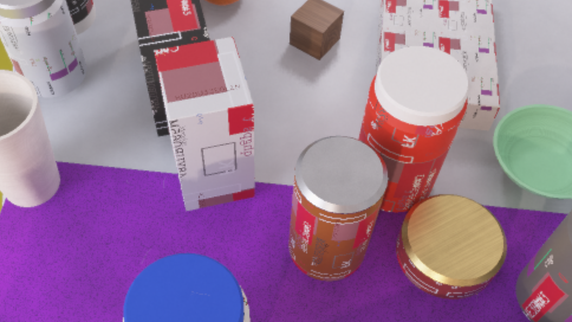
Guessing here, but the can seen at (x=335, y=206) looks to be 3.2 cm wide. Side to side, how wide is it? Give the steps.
Depth ≈ 47.3 cm
Edges: (293, 205), (377, 212)
Apparent size = sqrt((377 - 293)^2 + (212 - 205)^2) = 84 px
Focal length ≈ 660 px
Physical size = depth * apparent size / focal length = 47.3 * 84 / 660 = 6.0 cm
